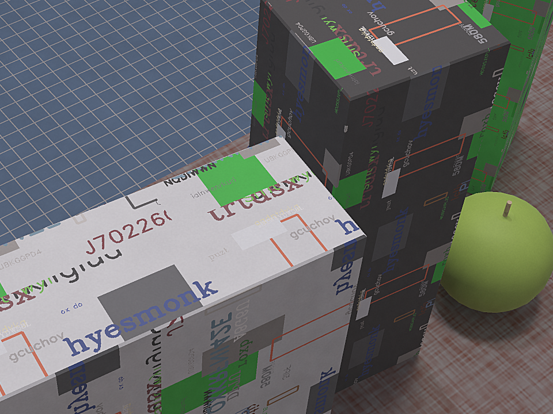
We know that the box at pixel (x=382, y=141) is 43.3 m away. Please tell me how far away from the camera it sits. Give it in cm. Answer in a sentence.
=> It looks closer to 43.3 centimetres, so I'd double-check that 43.3 m.
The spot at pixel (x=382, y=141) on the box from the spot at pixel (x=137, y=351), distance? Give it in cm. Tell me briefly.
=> Roughly 13.9 centimetres.
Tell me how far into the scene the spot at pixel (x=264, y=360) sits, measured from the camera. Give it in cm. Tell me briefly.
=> The spot at pixel (x=264, y=360) sits about 39.6 centimetres away.
